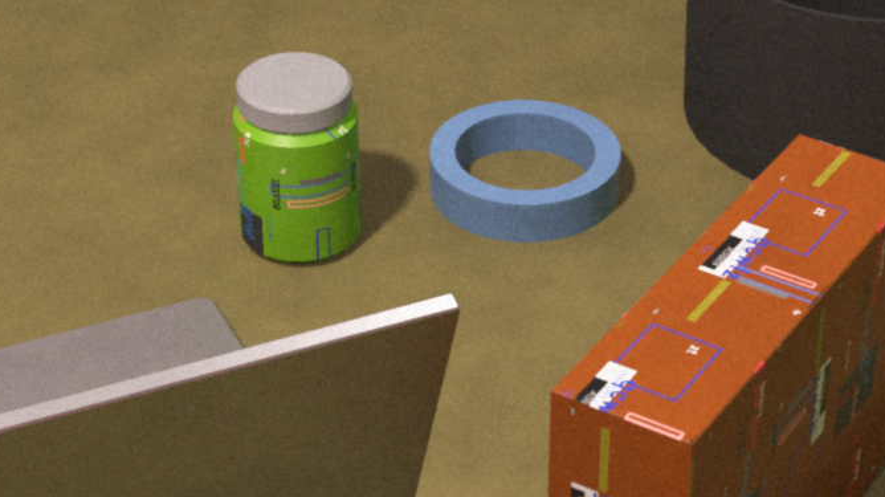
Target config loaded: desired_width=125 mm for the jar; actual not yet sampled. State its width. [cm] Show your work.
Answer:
Distance ≈ 133.1 cm
Endpoints: (236, 159), (357, 156)
Apparent size = √((357 − 236)² + (159 − 156)²) = 121 px
Focal length ≈ 2620 px
Real size = distance × apparent size ÷ focal length = 133.1 × 121 ÷ 2620 = 6.1 cm
